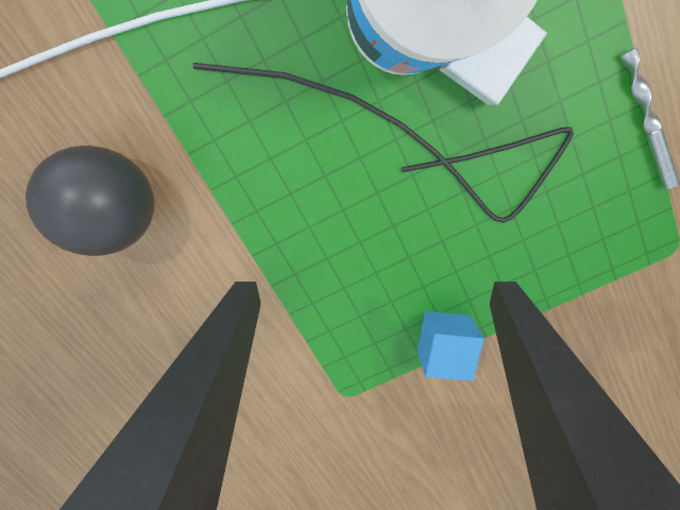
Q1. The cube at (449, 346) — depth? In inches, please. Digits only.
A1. 10.9

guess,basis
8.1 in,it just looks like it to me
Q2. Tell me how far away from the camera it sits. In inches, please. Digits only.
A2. 10.9

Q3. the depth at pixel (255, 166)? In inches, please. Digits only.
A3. 10.7

